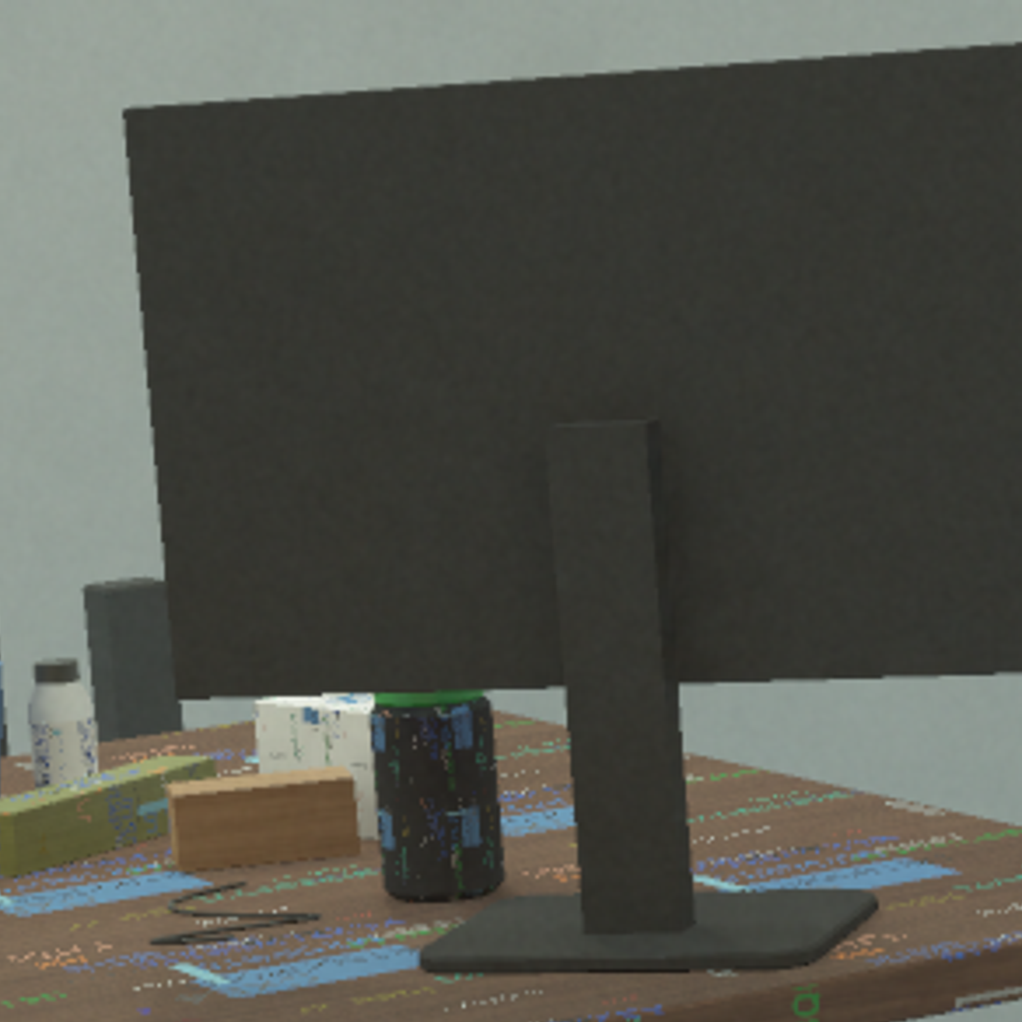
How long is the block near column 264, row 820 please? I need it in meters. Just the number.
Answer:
0.11
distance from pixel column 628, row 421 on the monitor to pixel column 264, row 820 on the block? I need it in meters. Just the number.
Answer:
0.48
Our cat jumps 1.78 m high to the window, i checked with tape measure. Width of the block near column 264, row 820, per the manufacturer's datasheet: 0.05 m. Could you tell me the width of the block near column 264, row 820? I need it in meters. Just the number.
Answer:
0.05
